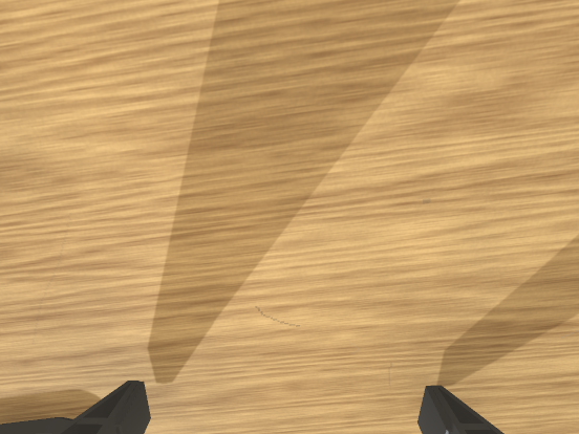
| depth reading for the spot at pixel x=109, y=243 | 0.08 m. |
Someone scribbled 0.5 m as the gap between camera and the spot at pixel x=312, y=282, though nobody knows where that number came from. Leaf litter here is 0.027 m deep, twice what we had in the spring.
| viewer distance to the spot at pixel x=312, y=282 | 0.09 m. |
